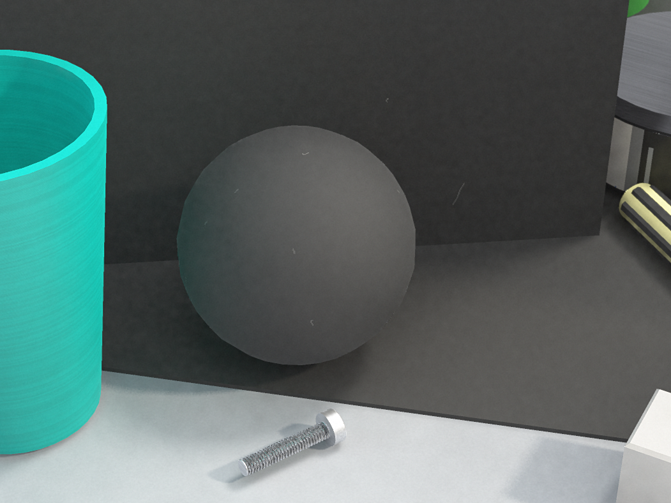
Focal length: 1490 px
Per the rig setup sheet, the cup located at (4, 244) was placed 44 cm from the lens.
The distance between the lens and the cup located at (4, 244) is 44 cm.
